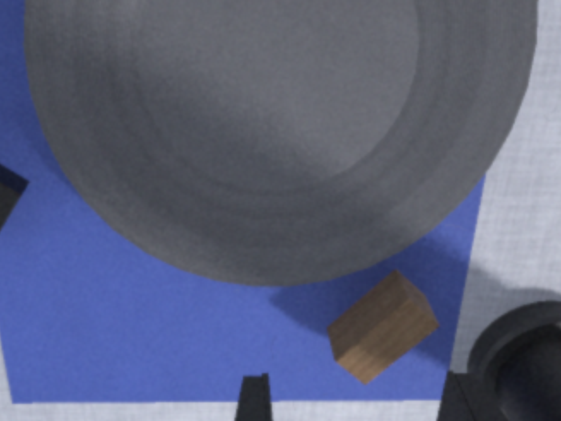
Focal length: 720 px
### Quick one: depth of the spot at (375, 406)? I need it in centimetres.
48.8

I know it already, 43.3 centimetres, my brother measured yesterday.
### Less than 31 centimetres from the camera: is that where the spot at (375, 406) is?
No

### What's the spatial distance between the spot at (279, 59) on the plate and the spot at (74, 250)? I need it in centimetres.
14.5

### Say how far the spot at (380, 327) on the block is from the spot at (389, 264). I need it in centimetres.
4

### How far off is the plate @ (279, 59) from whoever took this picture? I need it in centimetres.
34

